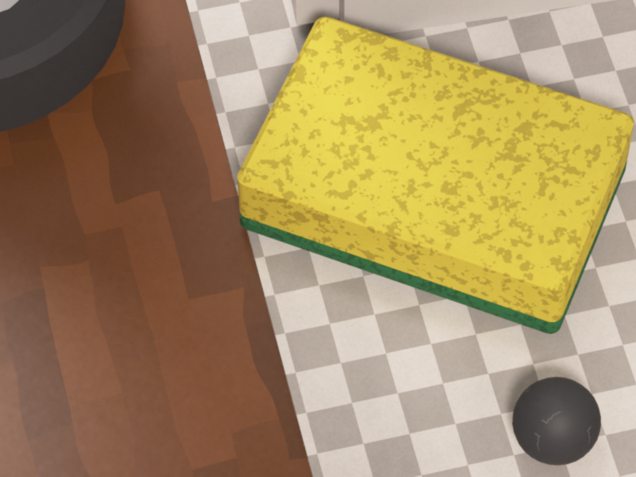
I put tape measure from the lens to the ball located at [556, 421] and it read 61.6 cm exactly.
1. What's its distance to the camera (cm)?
61.6 cm
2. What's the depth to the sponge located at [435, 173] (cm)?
65.1 cm
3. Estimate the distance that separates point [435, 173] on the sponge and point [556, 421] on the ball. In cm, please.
7.7 cm
